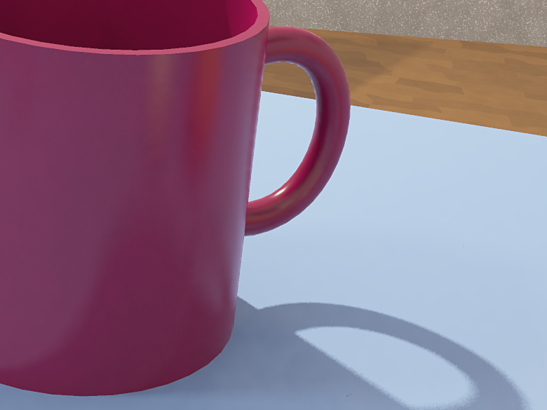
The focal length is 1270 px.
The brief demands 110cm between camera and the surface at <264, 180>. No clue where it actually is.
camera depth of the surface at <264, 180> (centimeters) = 44.5
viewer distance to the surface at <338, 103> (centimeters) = 35.8
